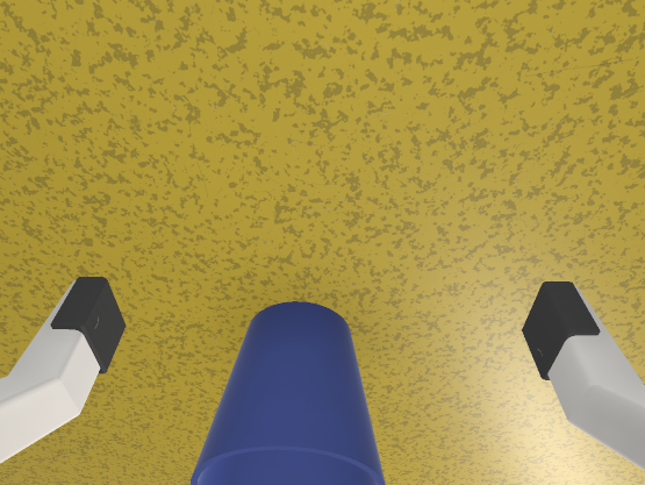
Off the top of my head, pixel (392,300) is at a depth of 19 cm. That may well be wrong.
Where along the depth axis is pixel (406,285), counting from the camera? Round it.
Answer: The camera is separated from pixel (406,285) by 24 cm.
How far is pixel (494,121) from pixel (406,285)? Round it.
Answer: The direct distance between pixel (494,121) and pixel (406,285) works out to 10 cm.
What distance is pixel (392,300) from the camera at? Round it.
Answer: Measured from the camera, pixel (392,300) is 25 cm away.
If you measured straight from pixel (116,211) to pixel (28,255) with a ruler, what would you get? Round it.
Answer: The straight-line distance between pixel (116,211) and pixel (28,255) is 6 cm.
